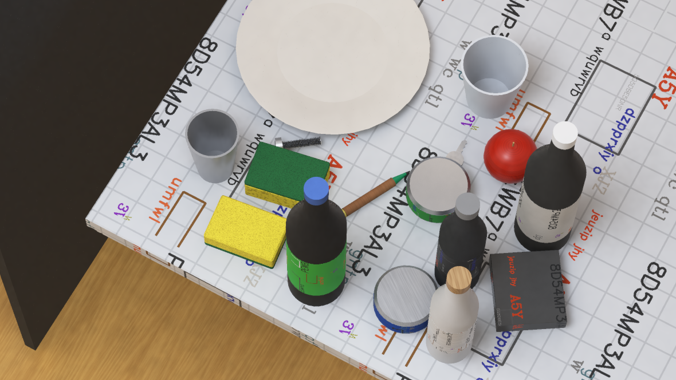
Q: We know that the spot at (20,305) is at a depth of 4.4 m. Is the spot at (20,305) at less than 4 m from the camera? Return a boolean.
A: False
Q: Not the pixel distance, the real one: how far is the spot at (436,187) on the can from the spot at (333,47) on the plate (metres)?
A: 0.33 m.
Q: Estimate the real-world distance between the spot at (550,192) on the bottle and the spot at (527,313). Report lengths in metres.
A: 0.25 m.
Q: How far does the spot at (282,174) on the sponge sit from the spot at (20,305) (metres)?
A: 0.9 m.
